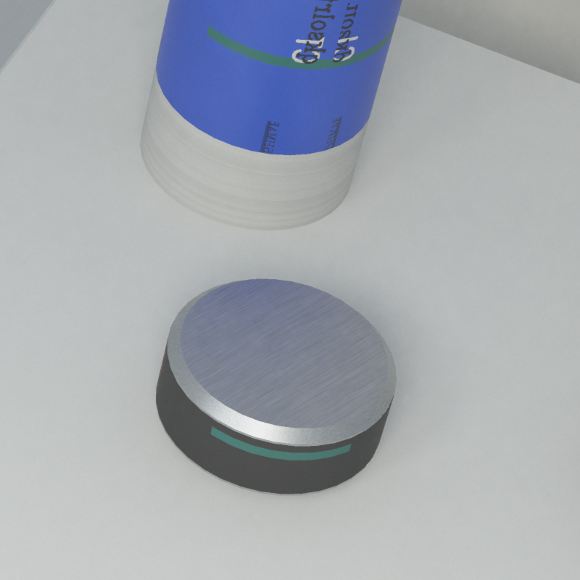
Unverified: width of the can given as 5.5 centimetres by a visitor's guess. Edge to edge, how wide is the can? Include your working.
Distance from the camera: about 105.8 cm
Edge pixels: (163, 359), (387, 415)
Apparent size = sqrt((387 - 163)^2 + (415 - 359)^2) = 231 px
Focal length: about 2940 px
Physical size = distance from the camera * apparent size / focal length = 105.8 * 231 / 2940 = 8.3 cm
